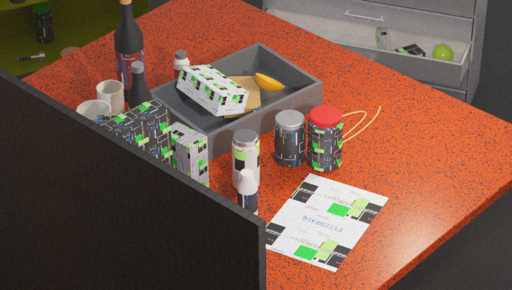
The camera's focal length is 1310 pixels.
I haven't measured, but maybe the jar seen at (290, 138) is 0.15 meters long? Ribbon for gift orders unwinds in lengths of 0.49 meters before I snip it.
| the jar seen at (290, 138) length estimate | 0.14 meters |
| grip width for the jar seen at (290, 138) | 0.07 meters |
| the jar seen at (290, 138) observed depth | 3.16 meters |
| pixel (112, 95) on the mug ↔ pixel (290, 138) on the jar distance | 0.49 meters |
